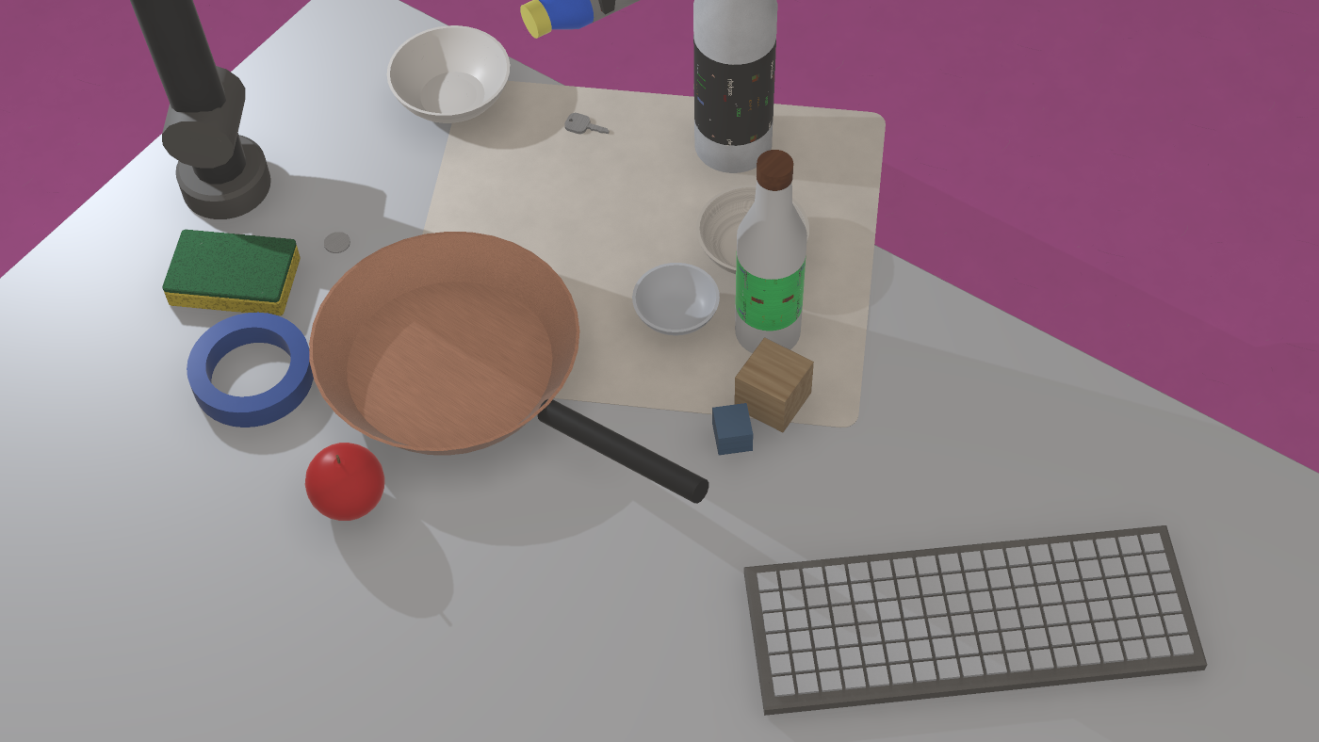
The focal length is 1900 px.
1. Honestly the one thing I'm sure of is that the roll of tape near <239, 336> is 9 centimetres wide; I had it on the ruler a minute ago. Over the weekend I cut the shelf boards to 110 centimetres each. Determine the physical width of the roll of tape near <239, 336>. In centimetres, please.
9 centimetres wide.
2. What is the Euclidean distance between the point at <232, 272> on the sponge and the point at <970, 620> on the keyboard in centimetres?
I get 62 centimetres.
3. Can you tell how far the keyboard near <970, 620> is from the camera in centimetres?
That's 129 centimetres.
